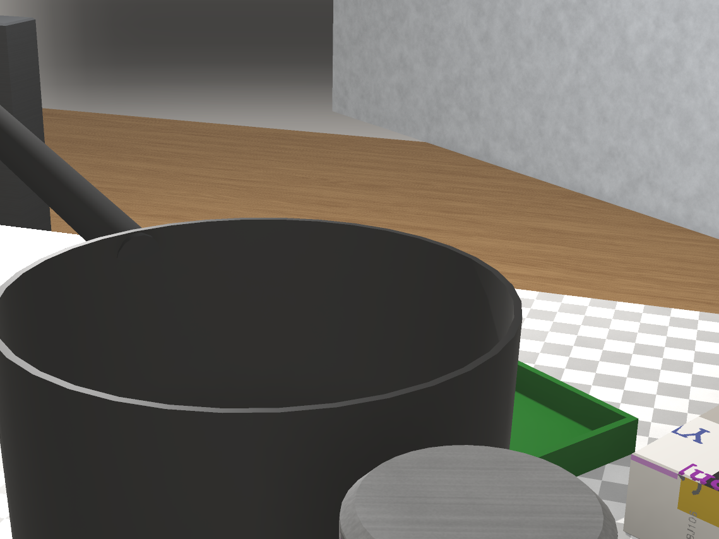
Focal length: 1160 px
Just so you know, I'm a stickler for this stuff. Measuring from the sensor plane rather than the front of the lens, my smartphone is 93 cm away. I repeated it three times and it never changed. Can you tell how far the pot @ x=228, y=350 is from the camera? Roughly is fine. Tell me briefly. The depth is 55 cm.
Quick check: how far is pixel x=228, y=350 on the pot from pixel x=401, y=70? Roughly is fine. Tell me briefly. Just about 489 cm.
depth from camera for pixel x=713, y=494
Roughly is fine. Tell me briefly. 46 cm.
